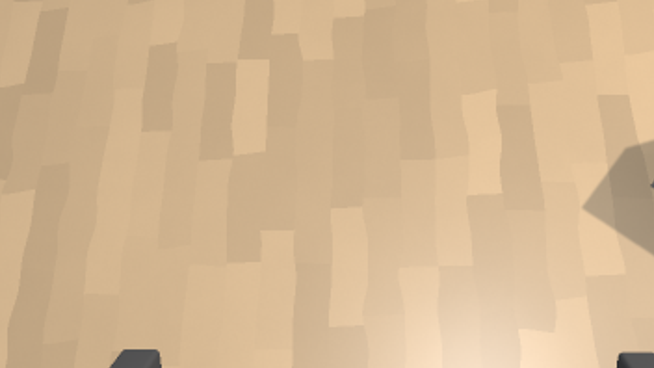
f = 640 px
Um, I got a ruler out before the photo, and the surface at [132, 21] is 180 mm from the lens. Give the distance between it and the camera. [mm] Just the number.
180

